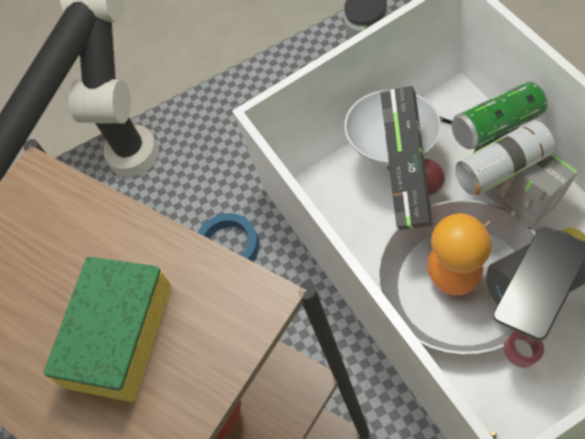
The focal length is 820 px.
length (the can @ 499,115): 14.1 cm
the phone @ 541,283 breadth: 6.7 cm
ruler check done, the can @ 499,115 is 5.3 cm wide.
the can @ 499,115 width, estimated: 5.3 cm
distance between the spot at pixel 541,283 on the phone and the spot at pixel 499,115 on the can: 24.5 cm
